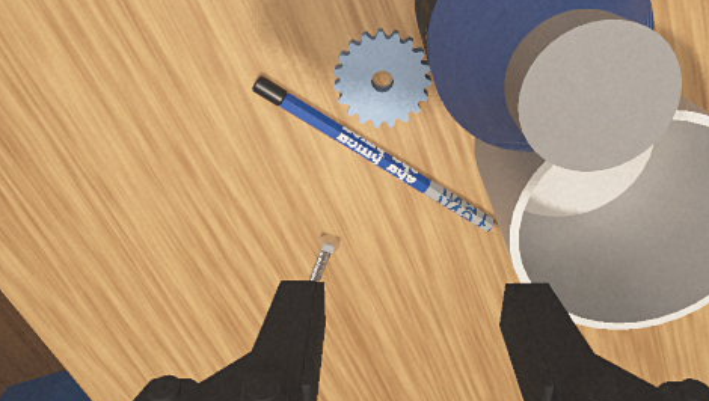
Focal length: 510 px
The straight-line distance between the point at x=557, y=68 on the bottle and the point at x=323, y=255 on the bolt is 192 mm.
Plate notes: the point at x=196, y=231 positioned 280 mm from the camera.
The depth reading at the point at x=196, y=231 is 280 mm.
